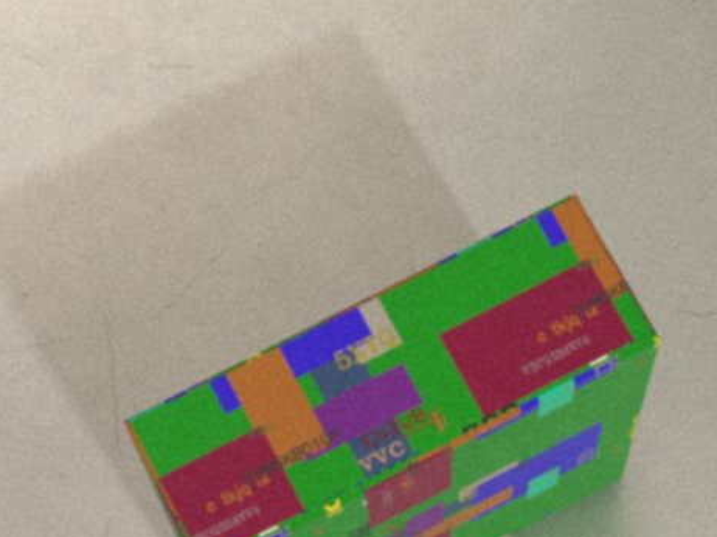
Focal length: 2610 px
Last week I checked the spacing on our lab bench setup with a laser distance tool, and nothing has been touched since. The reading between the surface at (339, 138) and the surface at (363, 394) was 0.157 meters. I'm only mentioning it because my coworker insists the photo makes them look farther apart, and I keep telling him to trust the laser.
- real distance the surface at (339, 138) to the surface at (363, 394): 0.157 meters.
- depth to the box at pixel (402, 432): 0.515 meters.
